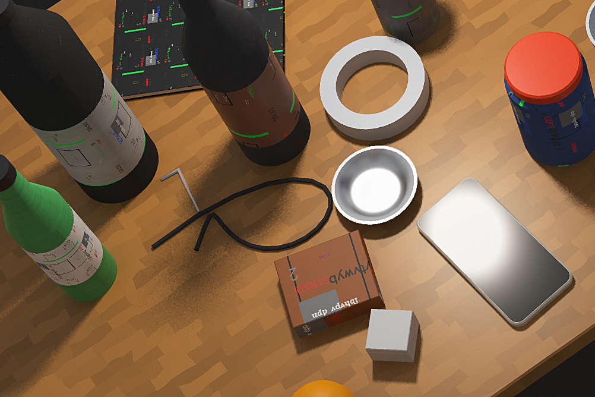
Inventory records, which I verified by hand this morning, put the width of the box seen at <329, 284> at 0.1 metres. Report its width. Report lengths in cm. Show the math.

Real size = 10.0 cm, as given
So the width is 10.0 cm.
